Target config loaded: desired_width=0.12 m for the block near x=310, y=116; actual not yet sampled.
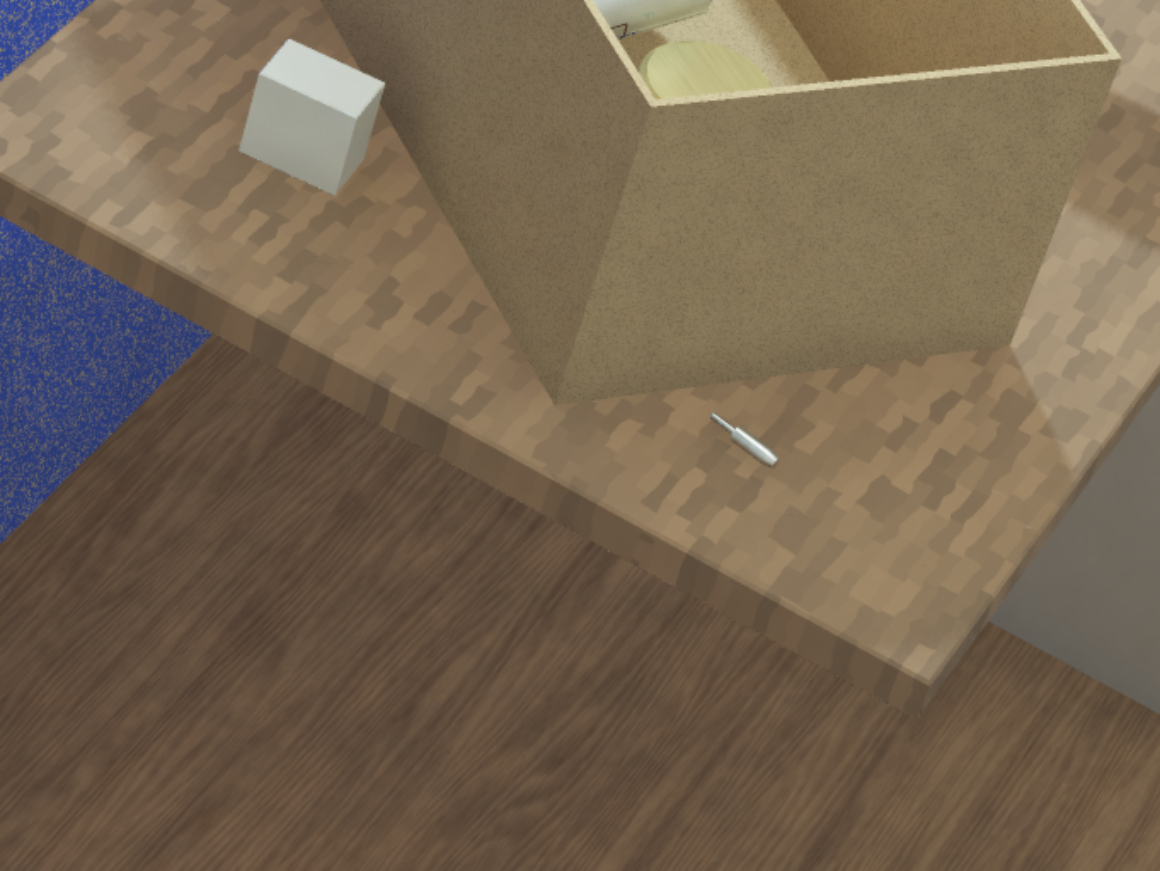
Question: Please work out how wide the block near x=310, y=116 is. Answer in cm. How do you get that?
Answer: Distance from the camera ≈ 302.2 cm
Edge pixels: (254, 90), (366, 142)
Size in the image = √((366 − 254)² + (142 − 90)²) = 123 px
Focal length ≈ 5290 px
Physical size = distance from the camera × size in the image / focal length = 302.2 × 123 / 5290 = 7.0 cm
